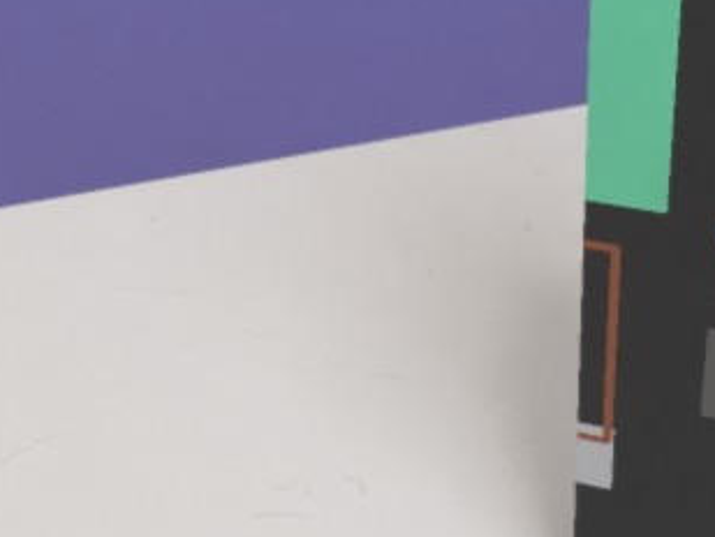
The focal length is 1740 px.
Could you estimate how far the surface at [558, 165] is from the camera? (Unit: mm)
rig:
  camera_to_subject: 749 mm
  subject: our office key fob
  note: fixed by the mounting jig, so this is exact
458 mm.

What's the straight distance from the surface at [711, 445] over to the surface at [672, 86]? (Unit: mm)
73 mm.

